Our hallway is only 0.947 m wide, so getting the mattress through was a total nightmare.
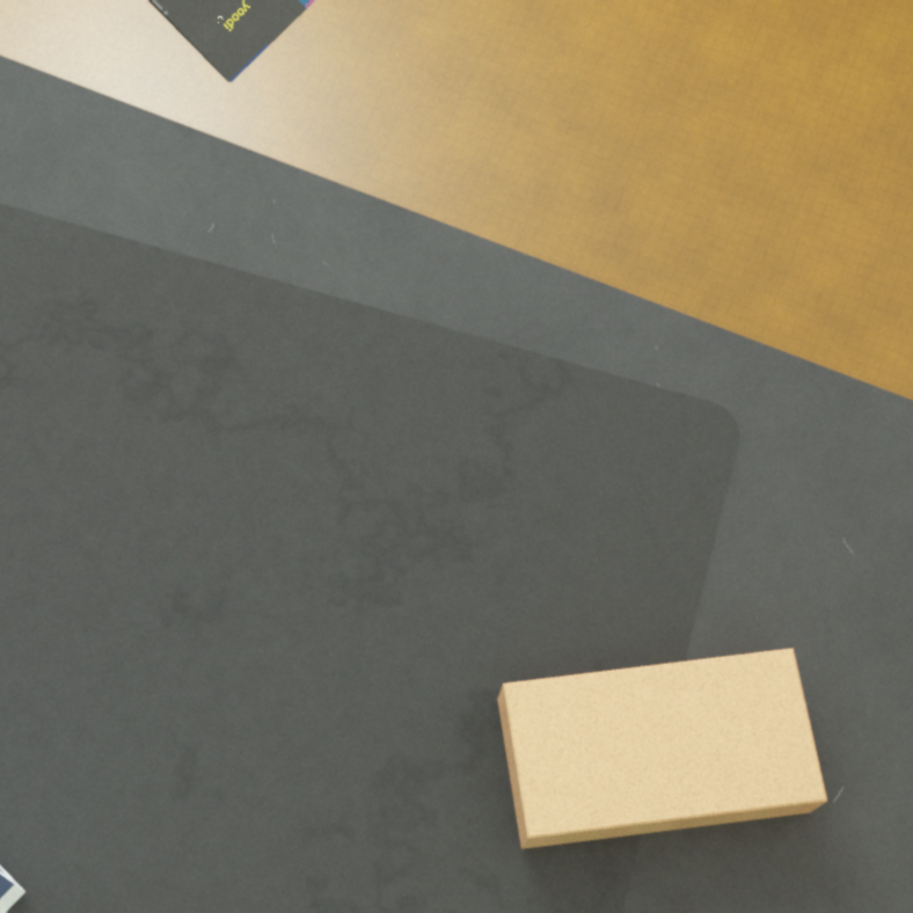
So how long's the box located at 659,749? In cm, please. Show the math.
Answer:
Depth ≈ 68.6 cm
Opposite edges: (508, 766), (809, 729)
Size in pixels = √((809 - 508)² + (766 - 729)²) = 303 px
Focal length ≈ 1750 px
Physical size = depth · size in pixels / focal length = 68.6 · 303 / 1750 = 11.9 cm
